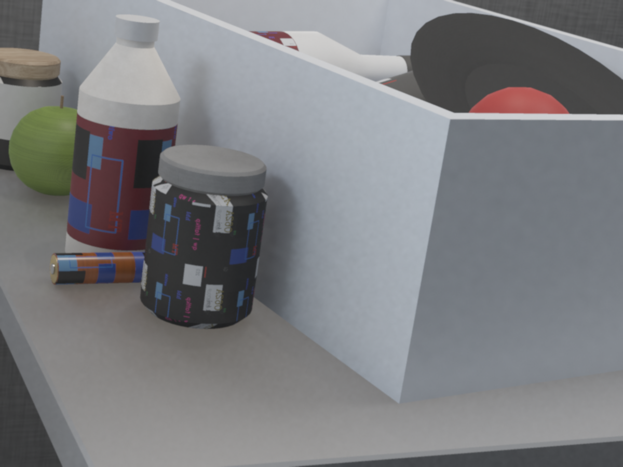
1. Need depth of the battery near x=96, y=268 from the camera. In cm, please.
Roughly 82.3 cm.
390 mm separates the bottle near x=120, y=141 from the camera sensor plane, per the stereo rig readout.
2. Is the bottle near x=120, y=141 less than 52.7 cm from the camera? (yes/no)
Yes.
